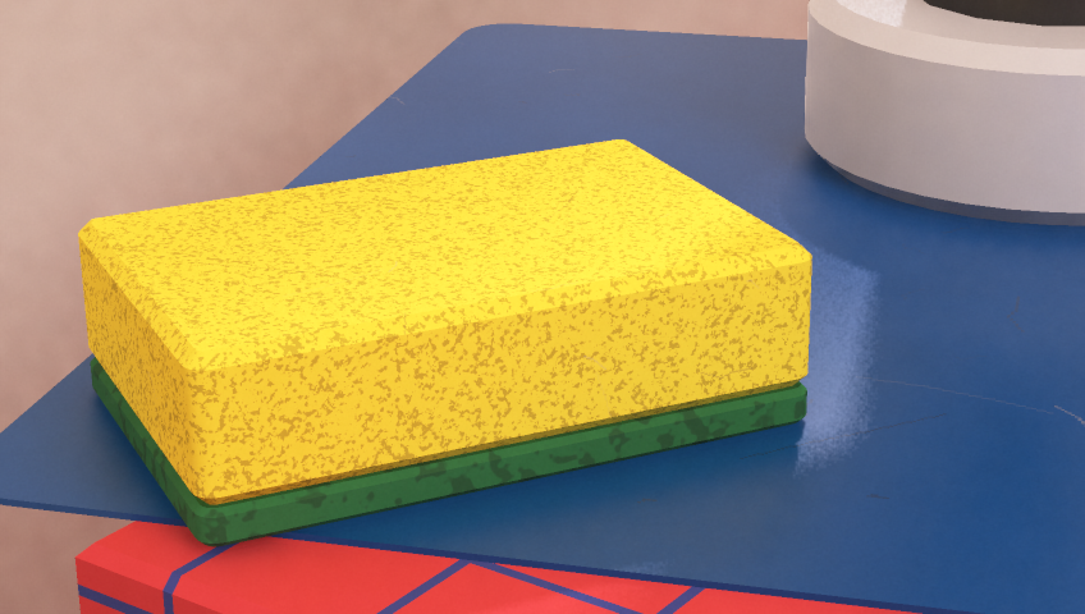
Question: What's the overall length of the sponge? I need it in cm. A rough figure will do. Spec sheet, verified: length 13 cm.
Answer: 13 cm

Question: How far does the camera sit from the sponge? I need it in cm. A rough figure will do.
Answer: Around 35 cm

